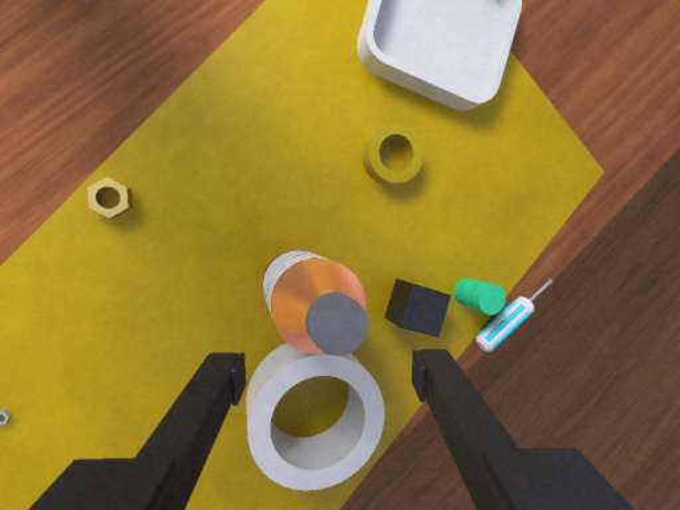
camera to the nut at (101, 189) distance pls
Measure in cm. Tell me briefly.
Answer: Maybe 28.3 centimeters.
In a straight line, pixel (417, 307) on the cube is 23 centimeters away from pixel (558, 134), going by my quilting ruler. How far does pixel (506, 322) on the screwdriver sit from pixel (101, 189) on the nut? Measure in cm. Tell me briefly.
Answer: Straight line: 35 centimeters.
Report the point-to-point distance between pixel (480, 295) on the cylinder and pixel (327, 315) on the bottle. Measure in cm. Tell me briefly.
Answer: 18.7 centimeters
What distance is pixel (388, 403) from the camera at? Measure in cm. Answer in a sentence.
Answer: The depth is 34.9 centimeters.
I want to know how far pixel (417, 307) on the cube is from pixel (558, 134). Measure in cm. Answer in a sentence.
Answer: The answer is 23 centimeters.
